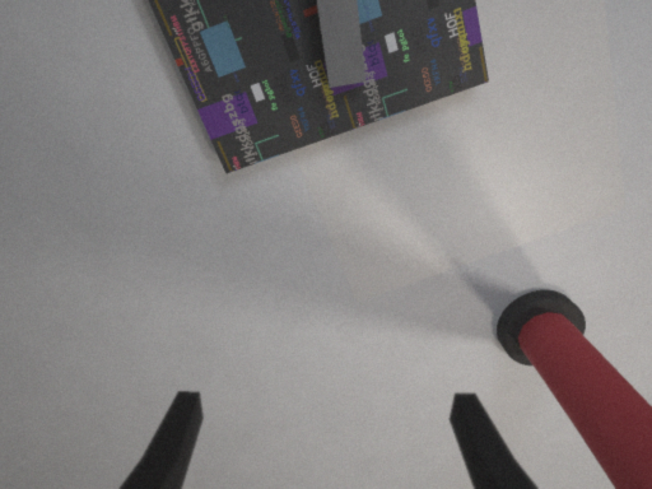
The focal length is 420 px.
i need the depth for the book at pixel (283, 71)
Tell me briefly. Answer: I'd say 334 millimeters.
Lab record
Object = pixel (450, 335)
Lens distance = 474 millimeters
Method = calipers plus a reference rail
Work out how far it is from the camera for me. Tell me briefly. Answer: It's 474 millimeters away.
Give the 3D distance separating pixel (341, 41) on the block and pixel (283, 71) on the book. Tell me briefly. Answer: It comes to 55 millimeters.
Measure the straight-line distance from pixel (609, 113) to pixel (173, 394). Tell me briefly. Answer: Straight line: 544 millimeters.
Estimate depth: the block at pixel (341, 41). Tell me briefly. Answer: 306 millimeters from the camera.
